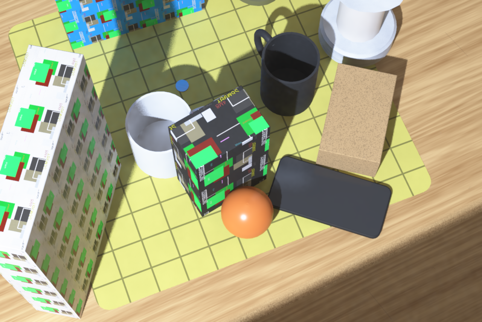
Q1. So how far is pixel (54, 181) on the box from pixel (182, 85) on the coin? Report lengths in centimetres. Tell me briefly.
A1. Around 38.7 cm, point to point.

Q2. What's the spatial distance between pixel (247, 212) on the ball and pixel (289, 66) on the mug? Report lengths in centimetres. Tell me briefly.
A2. Somewhere around 24.4 cm.

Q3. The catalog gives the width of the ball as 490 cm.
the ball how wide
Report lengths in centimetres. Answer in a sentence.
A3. About 6.5 cm, going by the photo. Is 490 cm a typo?

